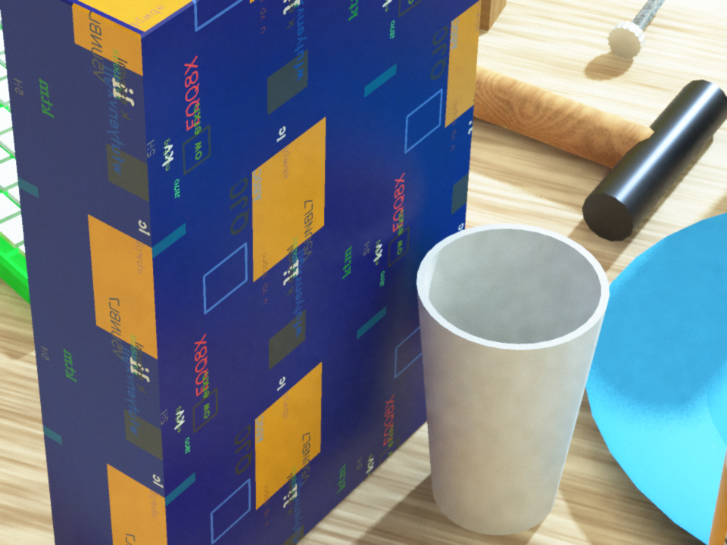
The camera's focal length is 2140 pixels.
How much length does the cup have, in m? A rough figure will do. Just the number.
0.13
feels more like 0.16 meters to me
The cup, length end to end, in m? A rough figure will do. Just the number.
0.13
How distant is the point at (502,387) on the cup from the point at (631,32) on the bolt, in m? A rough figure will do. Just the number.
0.37
